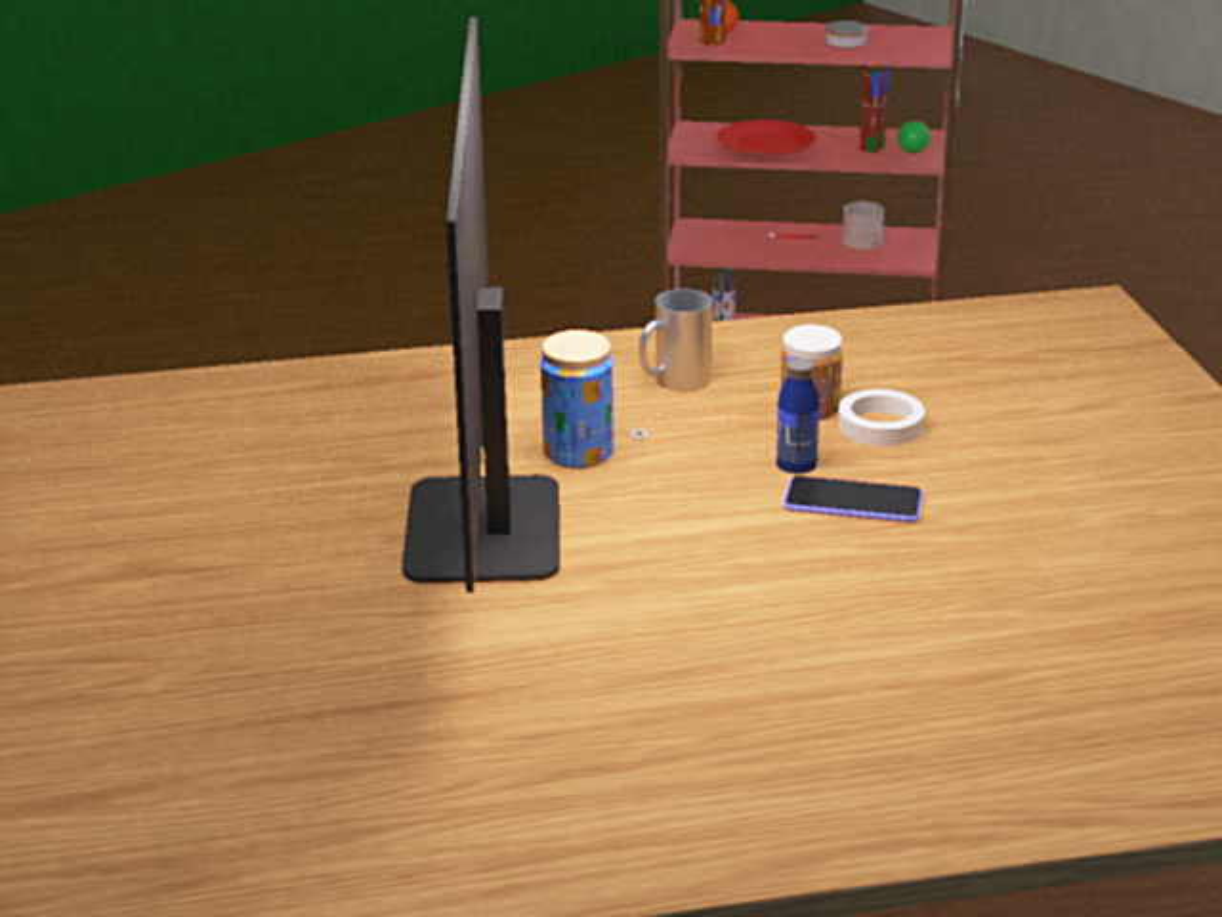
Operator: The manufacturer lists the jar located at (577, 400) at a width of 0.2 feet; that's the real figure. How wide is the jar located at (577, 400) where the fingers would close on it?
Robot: The width across the jar located at (577, 400) works out to 0.2 feet.
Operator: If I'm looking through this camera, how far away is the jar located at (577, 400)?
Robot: Relative to the camera, the jar located at (577, 400) sits at a depth of 5.7 feet.
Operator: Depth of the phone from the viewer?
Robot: The phone is at a depth of 5.6 feet.
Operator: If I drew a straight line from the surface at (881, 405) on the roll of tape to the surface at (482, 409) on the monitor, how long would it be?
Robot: The direct distance between the surface at (881, 405) on the roll of tape and the surface at (482, 409) on the monitor works out to 1.4 feet.
